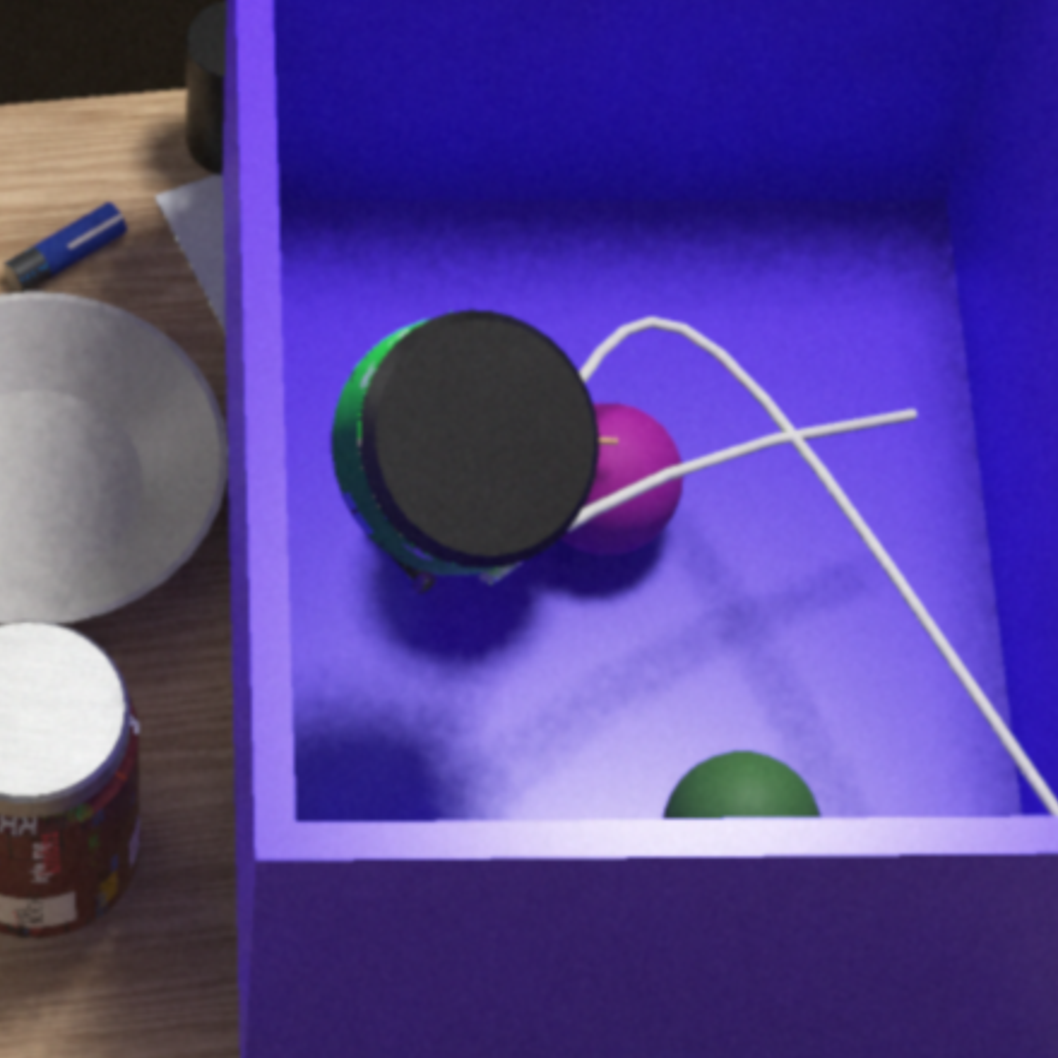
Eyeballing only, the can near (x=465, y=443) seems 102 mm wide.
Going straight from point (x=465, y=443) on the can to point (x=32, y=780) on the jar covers 181 mm.
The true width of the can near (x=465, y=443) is 88 mm.
